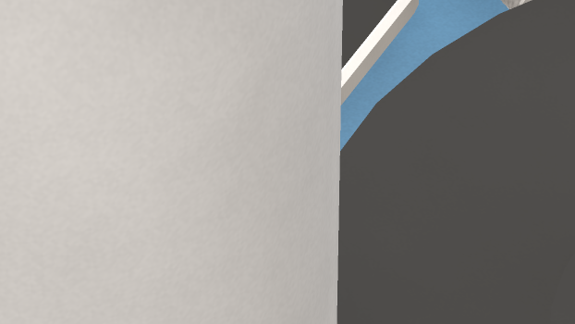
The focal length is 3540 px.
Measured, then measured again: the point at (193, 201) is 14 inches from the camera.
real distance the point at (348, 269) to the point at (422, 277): 0.5 inches
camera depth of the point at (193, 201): 14 inches
